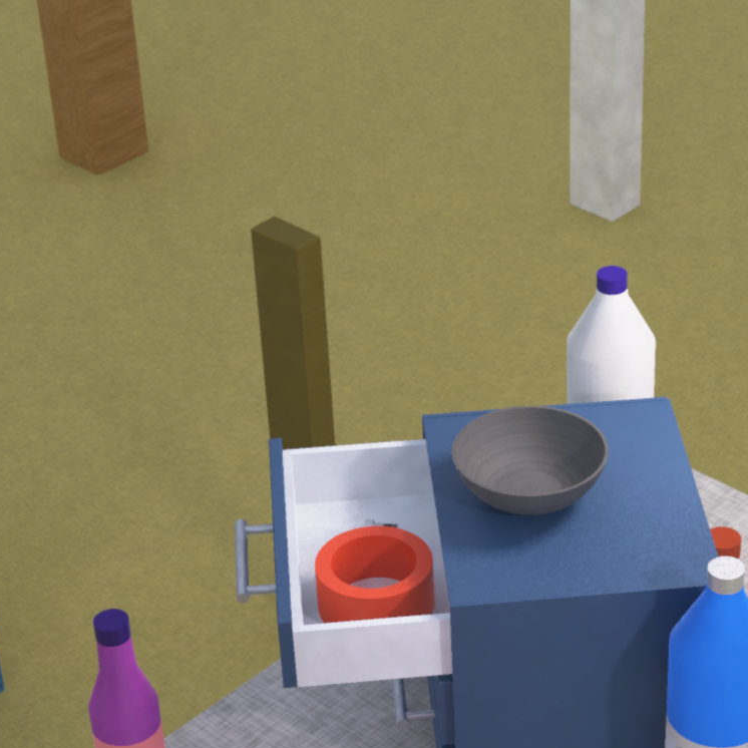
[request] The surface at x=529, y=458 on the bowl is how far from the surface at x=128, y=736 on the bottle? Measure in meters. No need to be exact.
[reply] 0.4 m
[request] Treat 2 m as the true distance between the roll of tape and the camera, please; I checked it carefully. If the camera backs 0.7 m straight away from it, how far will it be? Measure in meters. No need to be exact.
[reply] 2.7 m
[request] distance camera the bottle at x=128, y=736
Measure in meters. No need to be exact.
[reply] 1.9 m
